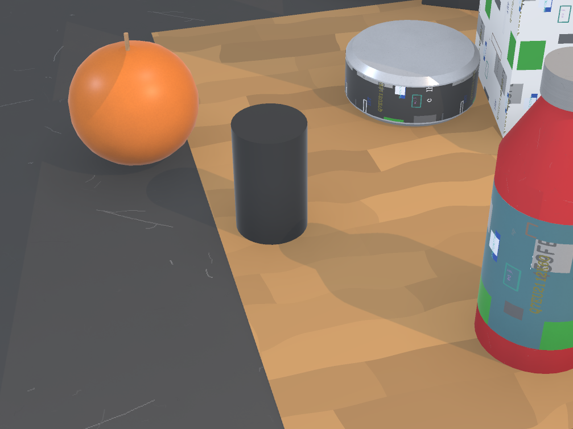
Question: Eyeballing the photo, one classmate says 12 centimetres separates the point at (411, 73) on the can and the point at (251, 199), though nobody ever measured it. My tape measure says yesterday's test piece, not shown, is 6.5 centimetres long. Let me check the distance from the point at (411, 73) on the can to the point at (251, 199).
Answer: approximately 15.1 centimetres

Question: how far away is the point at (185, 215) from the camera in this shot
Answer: approximately 54.6 centimetres

